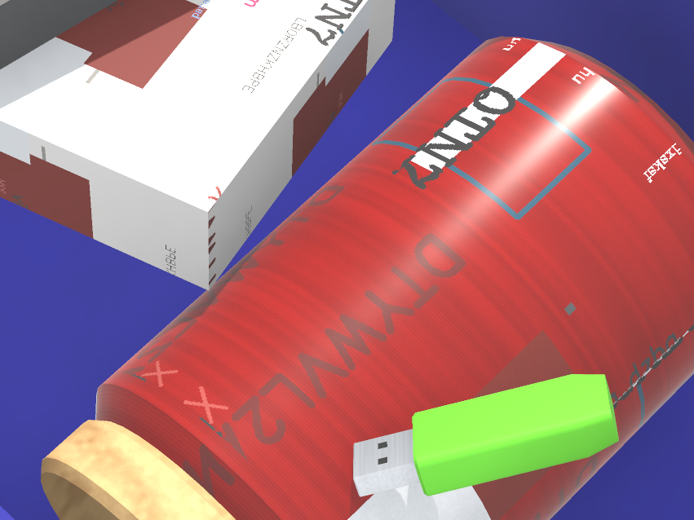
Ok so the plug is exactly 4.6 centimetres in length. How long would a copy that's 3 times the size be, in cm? That would be 13.8 centimetres.
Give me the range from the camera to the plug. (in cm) That's 41.3 centimetres.
